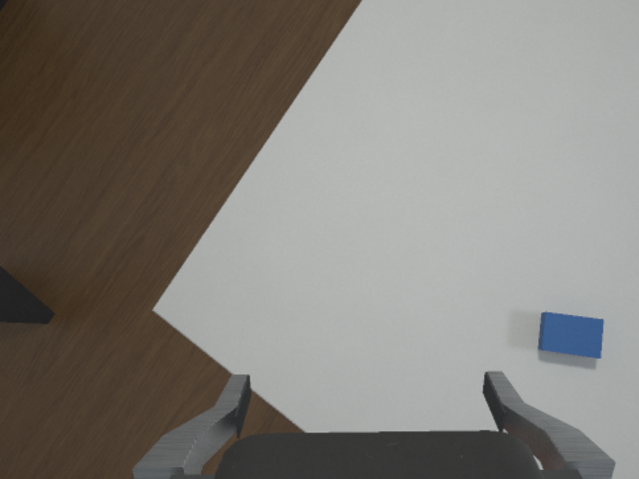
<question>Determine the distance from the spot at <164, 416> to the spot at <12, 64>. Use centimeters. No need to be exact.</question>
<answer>145 cm</answer>
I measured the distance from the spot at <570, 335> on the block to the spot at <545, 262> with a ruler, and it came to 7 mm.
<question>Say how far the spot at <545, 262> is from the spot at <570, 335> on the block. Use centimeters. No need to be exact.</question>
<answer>That 7 mm doesn't fit this picture. I'd estimate 7 cm.</answer>
